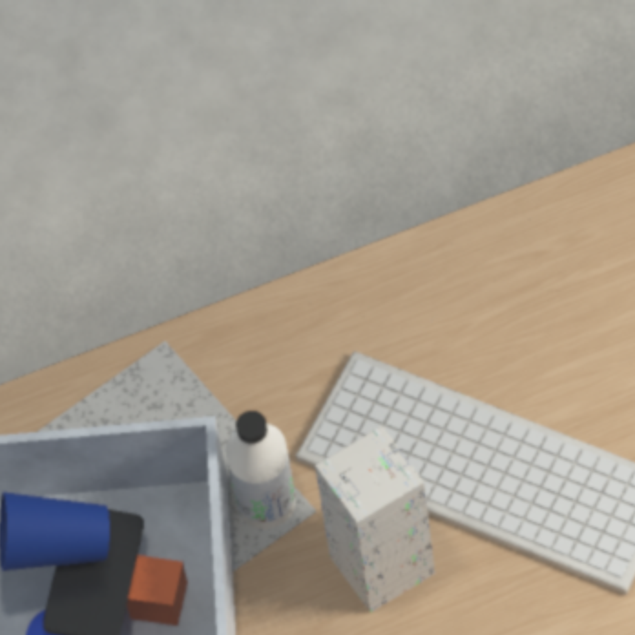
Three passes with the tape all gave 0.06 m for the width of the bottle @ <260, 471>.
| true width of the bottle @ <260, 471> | 0.06 m |
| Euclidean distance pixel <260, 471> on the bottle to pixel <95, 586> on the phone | 0.2 m |
